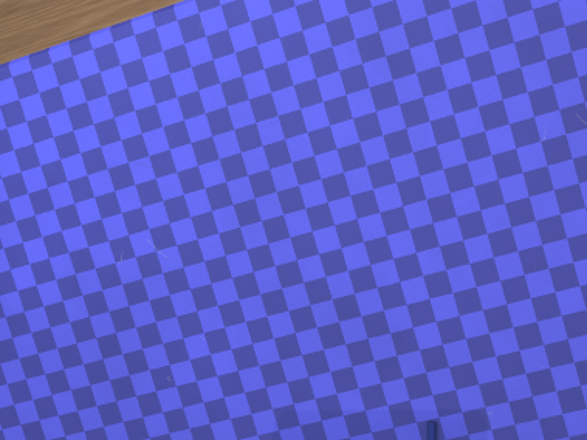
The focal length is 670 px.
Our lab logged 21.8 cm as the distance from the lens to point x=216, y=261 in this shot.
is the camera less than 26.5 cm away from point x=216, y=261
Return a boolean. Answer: true
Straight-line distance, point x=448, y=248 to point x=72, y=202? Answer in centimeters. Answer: Straight line: 12.3 cm.
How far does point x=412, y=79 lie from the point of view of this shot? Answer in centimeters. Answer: The camera is 19.4 cm from point x=412, y=79.
